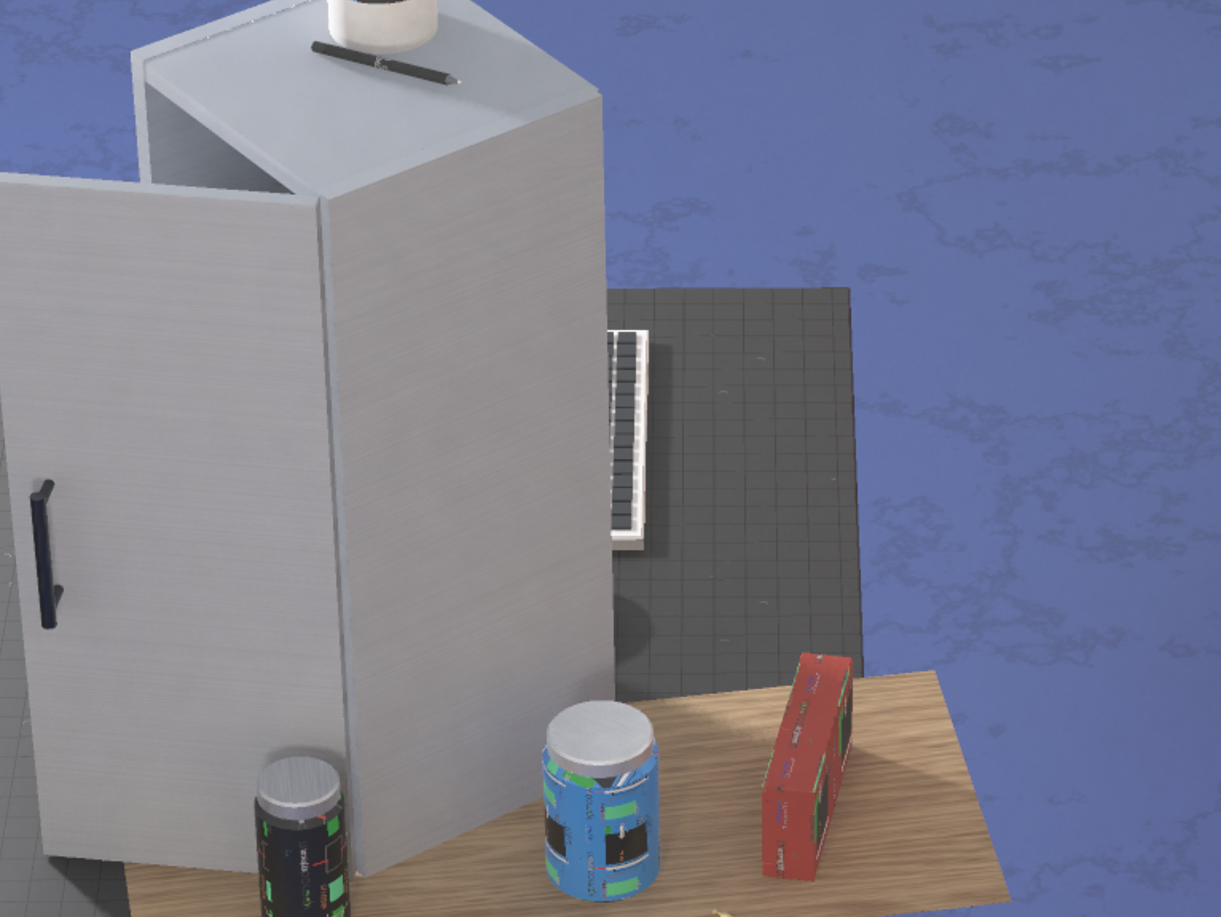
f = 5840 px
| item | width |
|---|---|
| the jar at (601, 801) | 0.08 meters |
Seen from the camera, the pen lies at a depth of 3.94 meters.
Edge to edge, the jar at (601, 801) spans 0.08 meters.
